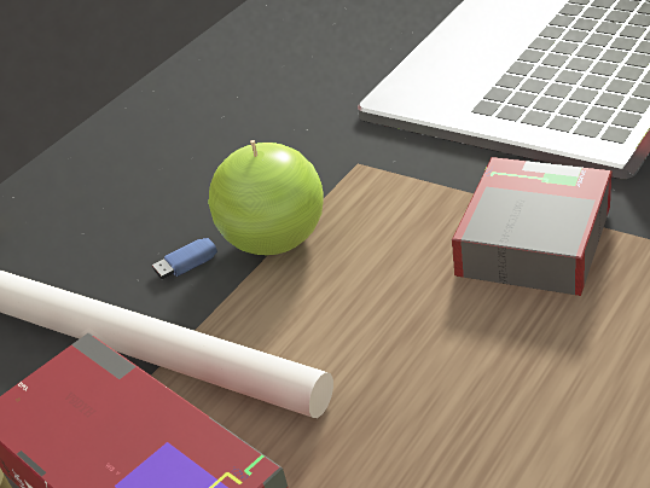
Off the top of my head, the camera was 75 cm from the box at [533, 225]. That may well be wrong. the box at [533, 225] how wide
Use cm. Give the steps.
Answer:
Distance: about 58.3 cm
Opposite edges: (465, 212), (601, 234)
Size in the image = sqrt((601 - 465)^2 + (234 - 212)^2) = 138 px
Focal length: about 1000 px
Physical size = distance * size in the image / focal length = 58.3 * 138 / 1000 = 8.0 cm
